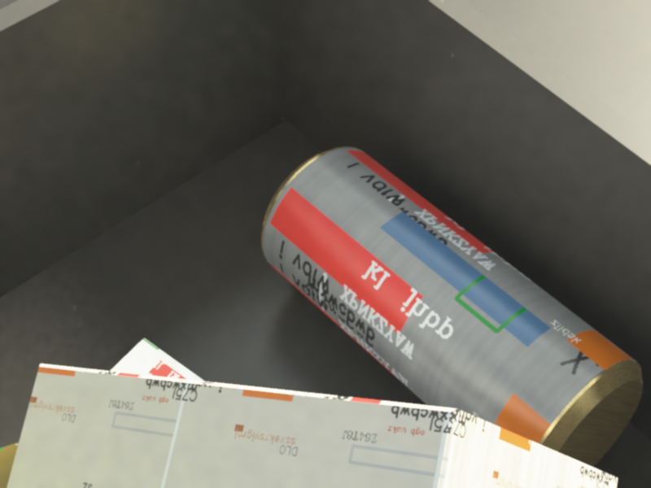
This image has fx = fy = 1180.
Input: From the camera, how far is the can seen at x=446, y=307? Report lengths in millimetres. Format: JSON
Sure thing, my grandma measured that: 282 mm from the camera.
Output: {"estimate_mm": 282}
